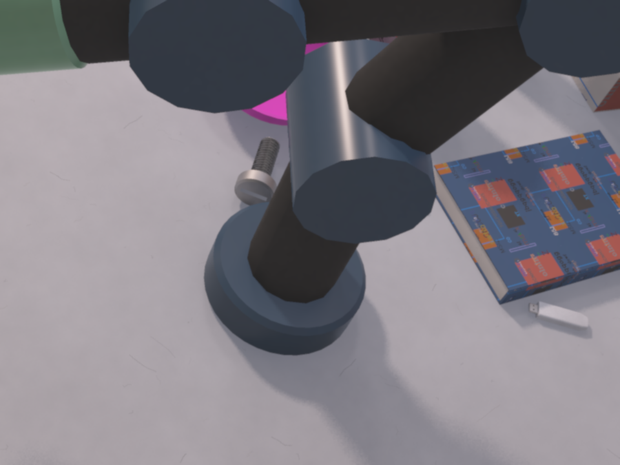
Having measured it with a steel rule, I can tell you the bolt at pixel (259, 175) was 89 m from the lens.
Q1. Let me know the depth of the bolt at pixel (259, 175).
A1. Roughly 89.2cm. The 89 m figure must have the wrong number or unit.

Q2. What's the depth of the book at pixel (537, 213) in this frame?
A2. Depth: 97.3cm.

